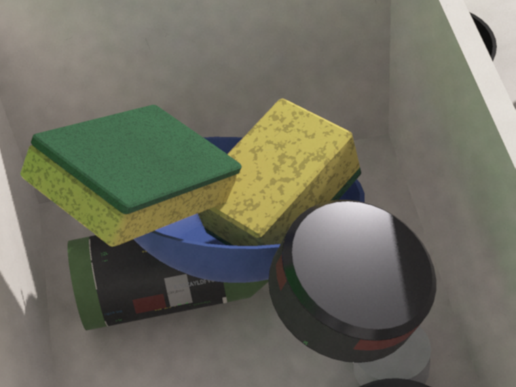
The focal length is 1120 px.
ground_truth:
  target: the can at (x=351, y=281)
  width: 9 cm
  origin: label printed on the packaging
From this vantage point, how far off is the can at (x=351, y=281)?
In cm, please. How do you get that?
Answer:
Actual size = 9.0 cm, as given
Endpoints: (281, 242), (422, 321)
Size in pixels = √((422 − 281)² + (321 − 242)²) = 162 px
Distance from the camera = focal length × actual size ÷ size in pixels = 1120 × 9.0 ÷ 162 = 62.2 cm
